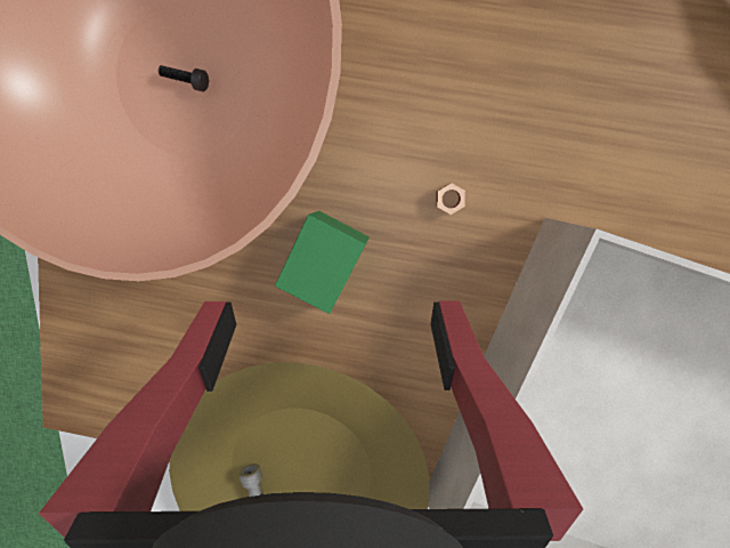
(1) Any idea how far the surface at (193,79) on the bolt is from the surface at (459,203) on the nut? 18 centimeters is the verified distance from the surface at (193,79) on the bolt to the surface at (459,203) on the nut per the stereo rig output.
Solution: 18 centimeters
